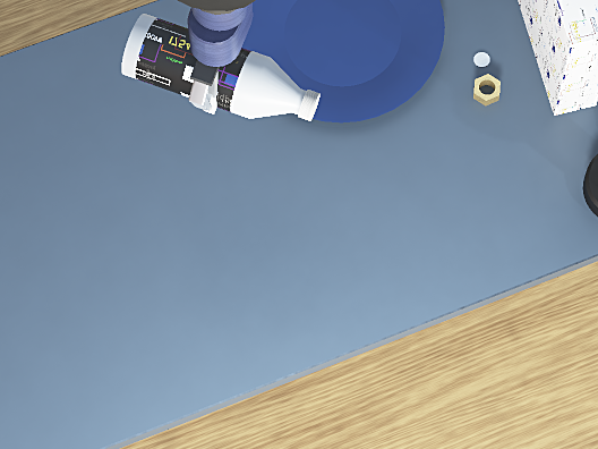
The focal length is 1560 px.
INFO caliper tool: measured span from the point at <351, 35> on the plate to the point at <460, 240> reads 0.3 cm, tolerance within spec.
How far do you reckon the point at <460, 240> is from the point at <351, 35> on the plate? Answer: 0.3 cm can't be right. It looks like about 0.3 metres.
